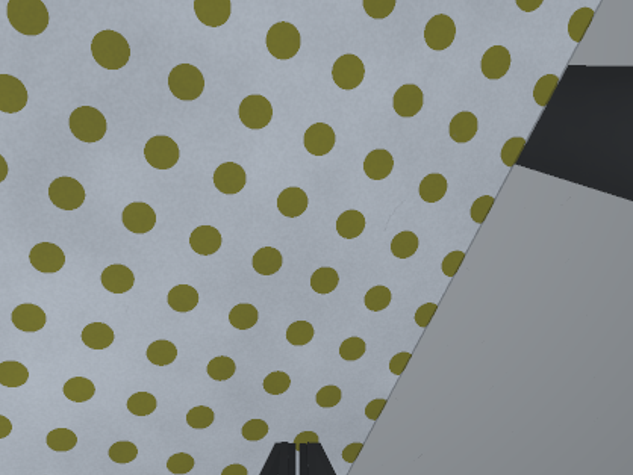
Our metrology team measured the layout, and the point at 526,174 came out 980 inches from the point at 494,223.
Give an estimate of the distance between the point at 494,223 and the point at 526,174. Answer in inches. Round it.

Roughly 5 inches. The 980 inches figure must have the wrong number or unit.

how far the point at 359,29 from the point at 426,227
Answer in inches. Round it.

Roughly 2 inches.

